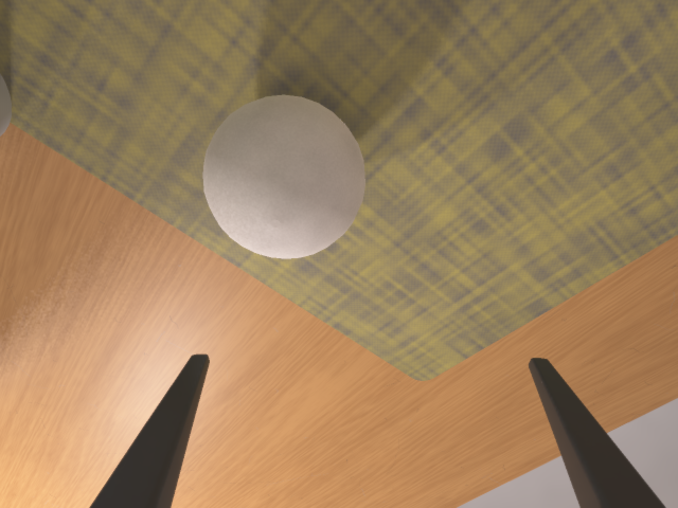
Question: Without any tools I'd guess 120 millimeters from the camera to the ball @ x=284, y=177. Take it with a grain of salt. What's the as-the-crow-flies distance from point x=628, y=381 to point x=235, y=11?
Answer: 341 millimeters

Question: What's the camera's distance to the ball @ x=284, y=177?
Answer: 154 millimeters

